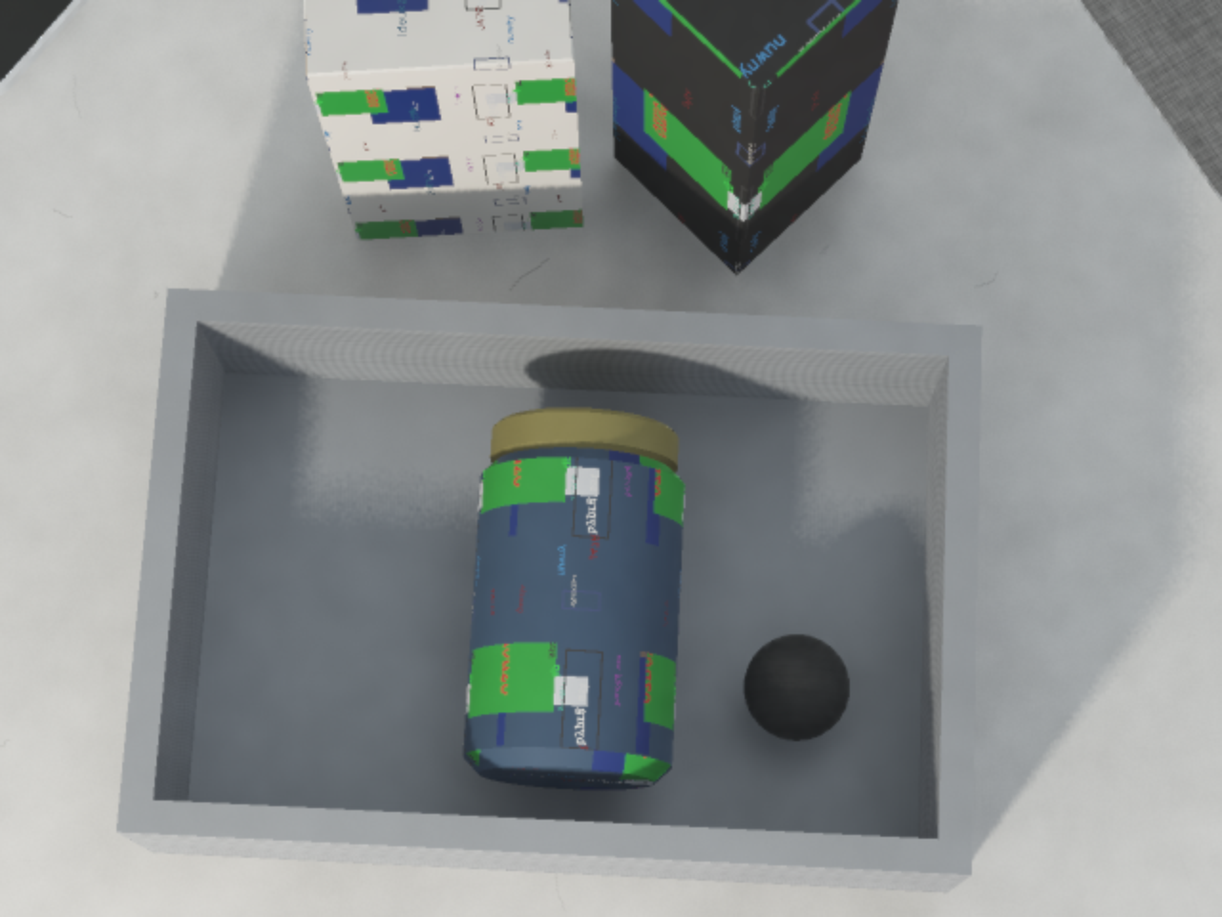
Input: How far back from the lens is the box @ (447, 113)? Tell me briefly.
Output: Roughly 94.2 centimetres.
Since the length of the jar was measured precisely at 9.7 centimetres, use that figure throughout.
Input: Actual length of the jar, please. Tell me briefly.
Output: It's 9.7 centimetres long.
